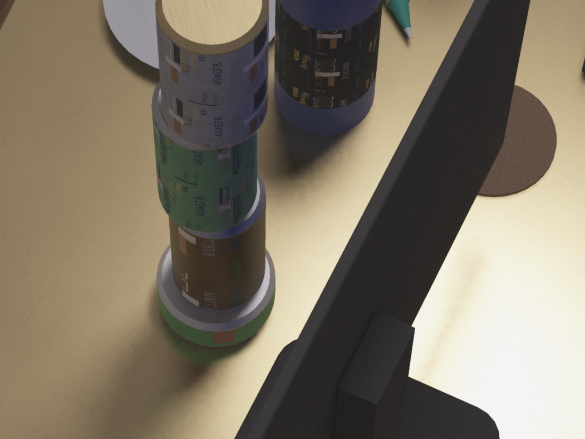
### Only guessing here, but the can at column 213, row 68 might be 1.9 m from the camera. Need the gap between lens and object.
That's 1.42 m.

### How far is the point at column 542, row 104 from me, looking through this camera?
About 1.85 m from the camera.

